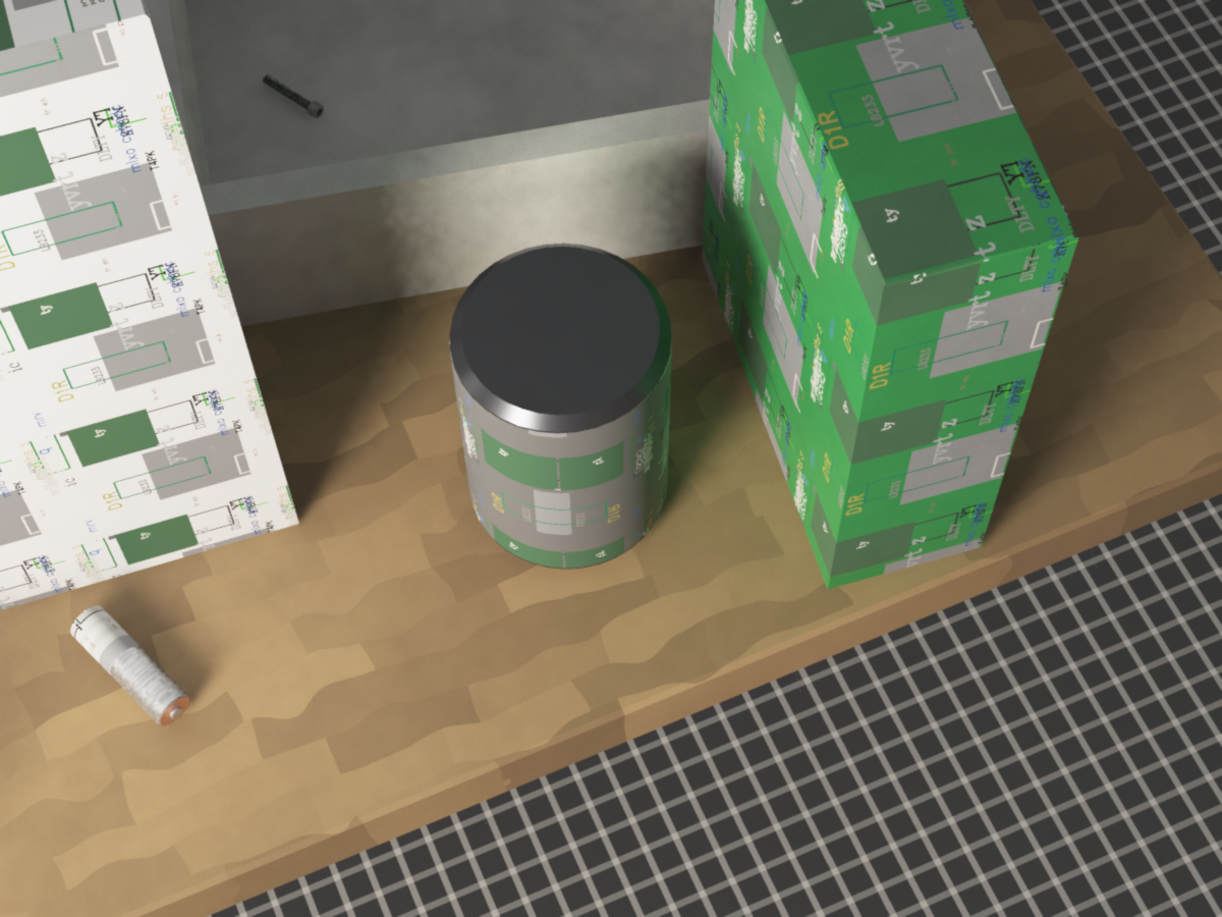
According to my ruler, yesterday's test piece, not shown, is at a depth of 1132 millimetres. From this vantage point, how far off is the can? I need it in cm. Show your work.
Real size ≈ 7.2 cm
Edges: (457, 406), (669, 406)
Size in pixels = 669 - 457 = 212 px
Focal length ≈ 2160 px
Depth = focal length · real size / size in pixels = 2160 · 7.2 / 212 = 73.4 cm
